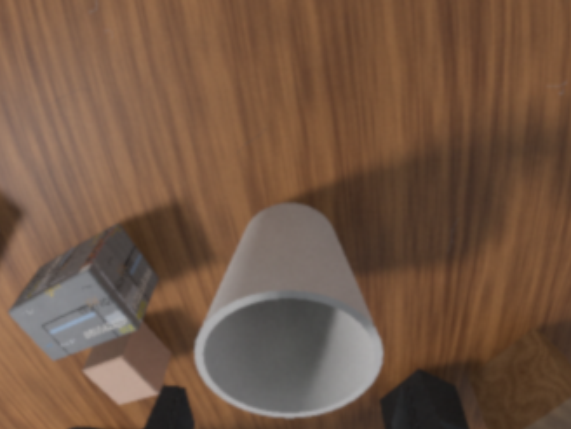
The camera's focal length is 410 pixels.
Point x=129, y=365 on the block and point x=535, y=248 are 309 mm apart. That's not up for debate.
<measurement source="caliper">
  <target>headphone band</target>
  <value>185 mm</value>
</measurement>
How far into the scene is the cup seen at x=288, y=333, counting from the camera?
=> 242 mm
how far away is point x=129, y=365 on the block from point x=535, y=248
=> 309 mm
